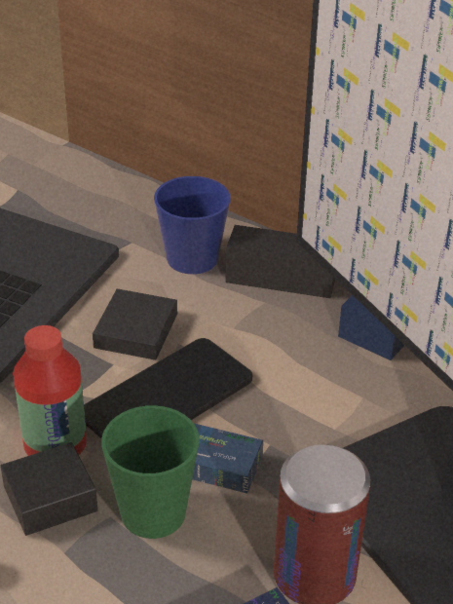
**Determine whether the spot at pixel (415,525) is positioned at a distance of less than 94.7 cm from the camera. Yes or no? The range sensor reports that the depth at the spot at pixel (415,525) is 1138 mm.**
No.

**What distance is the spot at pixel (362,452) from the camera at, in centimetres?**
It's 121.3 cm away.

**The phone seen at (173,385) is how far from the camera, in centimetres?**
128.9 cm from the camera.

